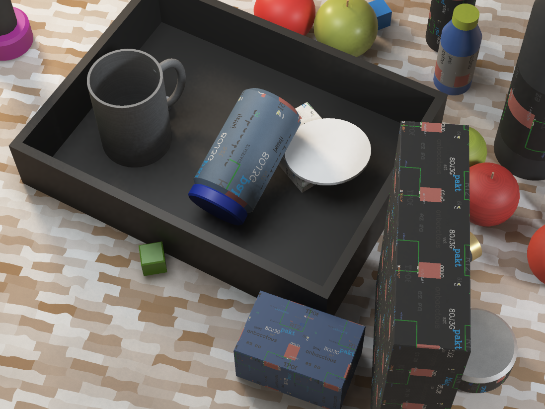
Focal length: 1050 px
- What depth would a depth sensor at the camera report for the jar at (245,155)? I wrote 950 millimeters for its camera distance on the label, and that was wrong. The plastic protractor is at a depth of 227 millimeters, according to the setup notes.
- It's roughly 1149 millimeters from the lens.
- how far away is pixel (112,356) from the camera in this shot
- About 1119 millimeters.
